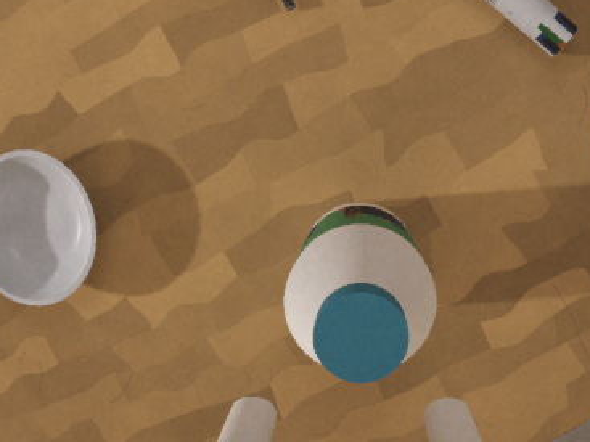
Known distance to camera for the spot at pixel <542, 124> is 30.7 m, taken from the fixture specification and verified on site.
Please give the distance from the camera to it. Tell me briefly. It looks closer to 30.7 centimeters, so I'd double-check that 30.7 m.
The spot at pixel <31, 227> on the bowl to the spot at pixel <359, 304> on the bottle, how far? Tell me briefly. Approximately 22.5 centimeters.
